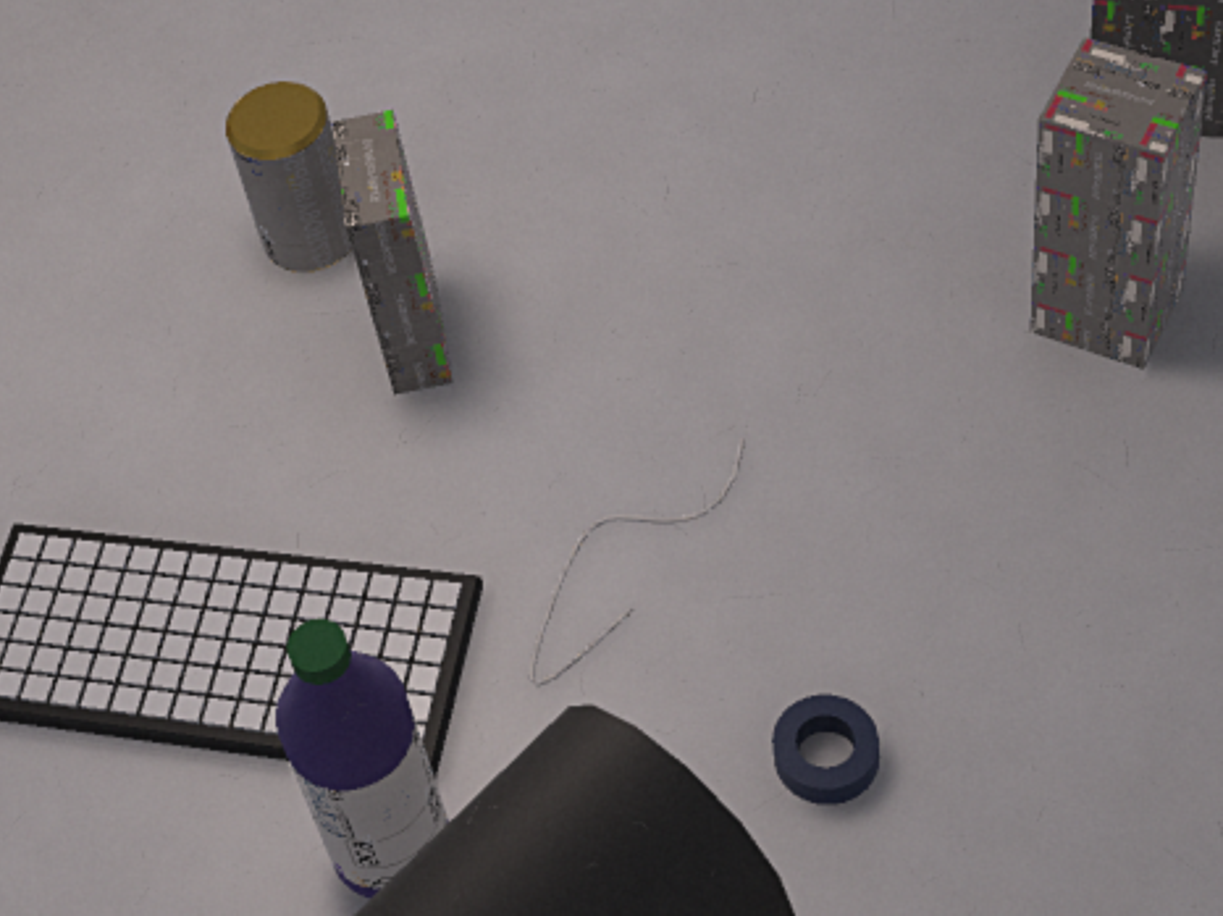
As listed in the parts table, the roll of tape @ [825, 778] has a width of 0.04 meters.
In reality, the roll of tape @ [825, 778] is 0.04 meters wide.
